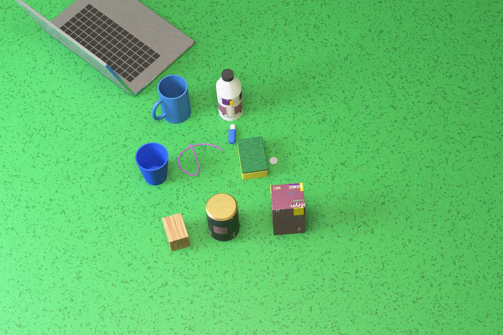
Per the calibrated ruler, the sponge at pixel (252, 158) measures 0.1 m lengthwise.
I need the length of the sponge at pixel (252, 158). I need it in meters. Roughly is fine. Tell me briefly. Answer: The true length of the sponge at pixel (252, 158), not its pixel size, is 0.1 m.
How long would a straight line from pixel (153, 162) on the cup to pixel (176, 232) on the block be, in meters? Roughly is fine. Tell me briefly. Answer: The distance from pixel (153, 162) on the cup to pixel (176, 232) on the block is 0.2 m.
